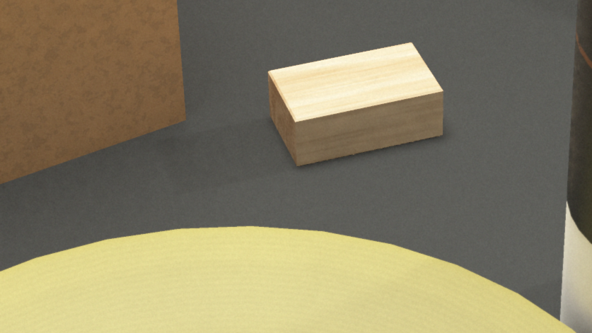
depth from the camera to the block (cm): 55.4
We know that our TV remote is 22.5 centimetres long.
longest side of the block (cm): 4.6
